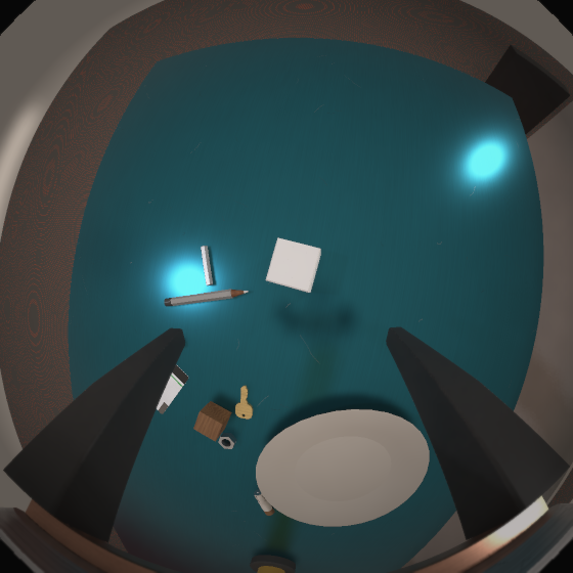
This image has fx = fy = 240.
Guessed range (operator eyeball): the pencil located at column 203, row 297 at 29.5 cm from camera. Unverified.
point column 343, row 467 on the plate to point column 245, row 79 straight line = 55.7 cm
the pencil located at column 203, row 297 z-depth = 24.8 cm
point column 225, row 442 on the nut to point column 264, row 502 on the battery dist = 11.2 cm
